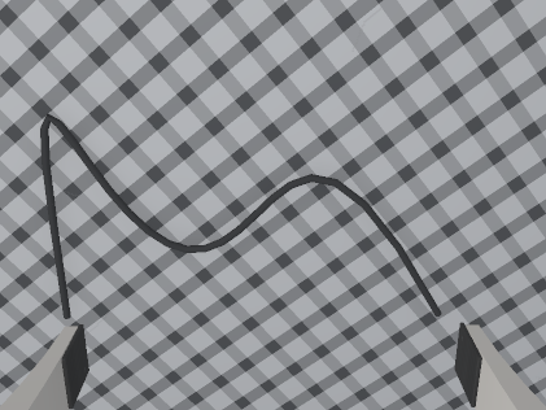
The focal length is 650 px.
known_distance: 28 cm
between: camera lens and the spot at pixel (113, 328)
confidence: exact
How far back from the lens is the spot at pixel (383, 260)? 26.5 cm.
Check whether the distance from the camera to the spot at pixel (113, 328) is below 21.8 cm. No.
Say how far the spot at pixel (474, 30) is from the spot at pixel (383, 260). 9.5 cm.
